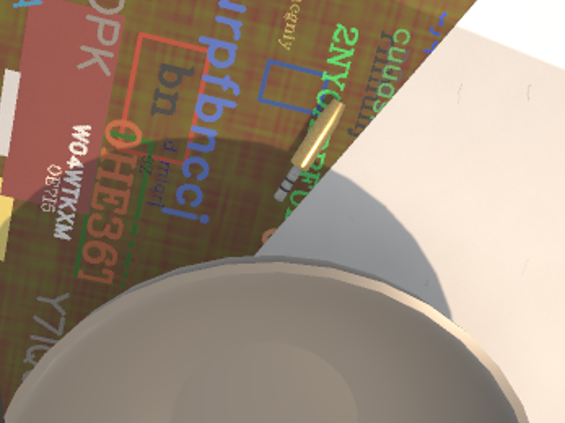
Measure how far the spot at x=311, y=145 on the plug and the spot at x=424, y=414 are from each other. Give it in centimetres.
About 10.7 cm.
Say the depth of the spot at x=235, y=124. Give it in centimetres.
Approximately 27.6 cm.
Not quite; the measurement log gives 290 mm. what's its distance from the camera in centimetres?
That's given as 29 cm.
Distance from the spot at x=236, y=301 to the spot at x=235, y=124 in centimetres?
I get 6.4 cm.
